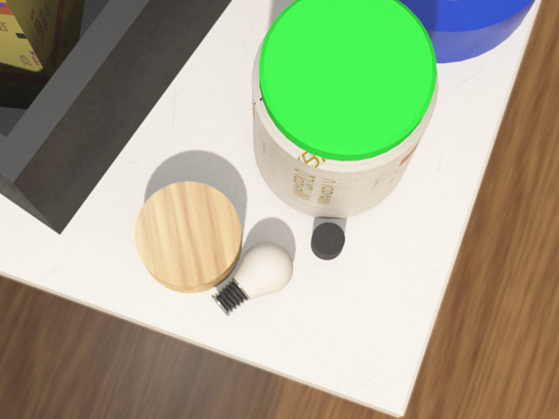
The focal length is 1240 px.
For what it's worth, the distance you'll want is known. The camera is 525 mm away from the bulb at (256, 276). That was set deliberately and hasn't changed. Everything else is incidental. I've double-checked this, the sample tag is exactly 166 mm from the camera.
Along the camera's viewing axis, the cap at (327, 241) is 535 mm out.
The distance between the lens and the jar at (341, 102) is 444 mm.
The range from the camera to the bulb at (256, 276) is 525 mm.
